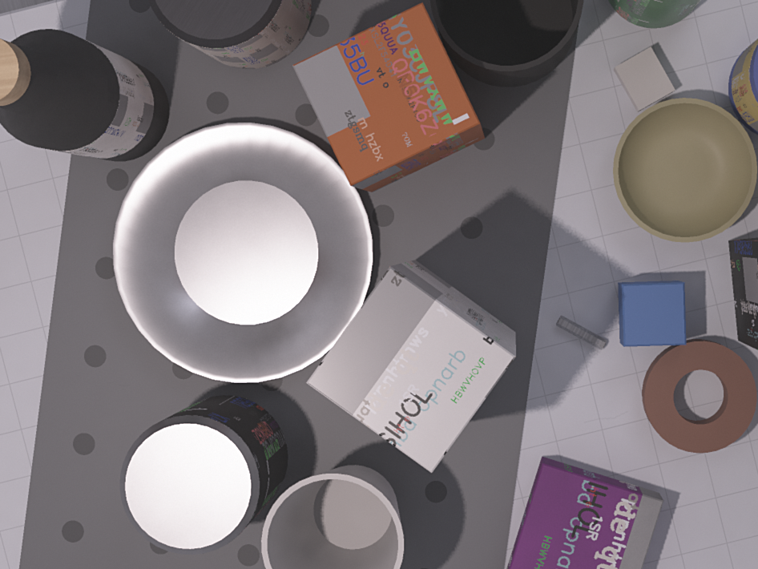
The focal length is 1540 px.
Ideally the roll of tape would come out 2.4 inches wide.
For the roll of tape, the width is 2.7 inches.
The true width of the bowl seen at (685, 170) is 3.3 inches.
